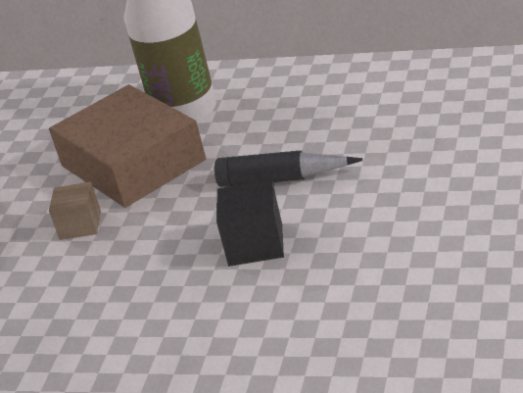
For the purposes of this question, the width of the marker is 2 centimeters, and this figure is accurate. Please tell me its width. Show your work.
Physical span = 2.0 cm (as stated)
There's nothing to calculate: the width is 2.0 cm.
